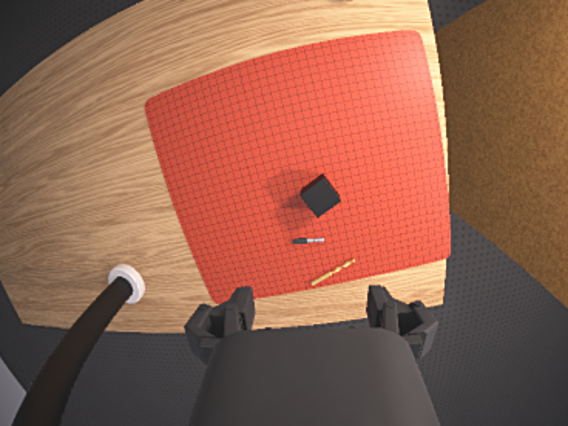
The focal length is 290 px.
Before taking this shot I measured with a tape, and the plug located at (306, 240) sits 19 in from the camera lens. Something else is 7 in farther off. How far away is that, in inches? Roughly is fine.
26 in
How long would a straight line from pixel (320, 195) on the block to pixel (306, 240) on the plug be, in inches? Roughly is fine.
4 in
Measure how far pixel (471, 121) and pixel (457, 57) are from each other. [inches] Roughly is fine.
9 in
